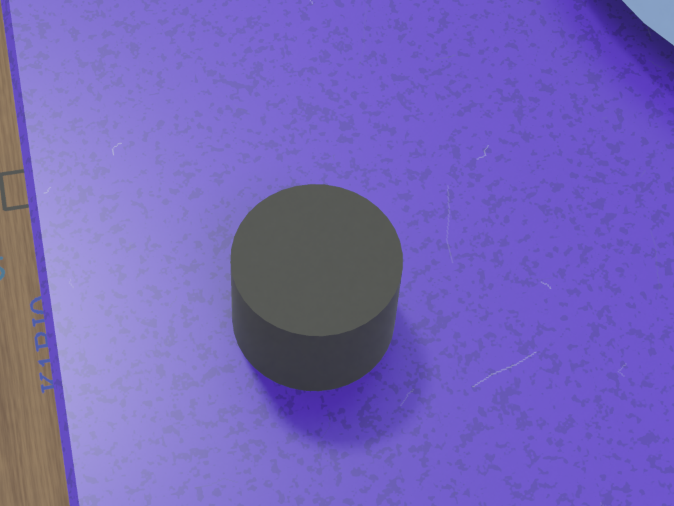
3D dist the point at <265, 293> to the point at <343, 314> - 0.016 m
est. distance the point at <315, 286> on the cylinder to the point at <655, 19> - 0.11 m
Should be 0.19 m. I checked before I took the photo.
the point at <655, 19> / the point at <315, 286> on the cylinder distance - 0.19 m
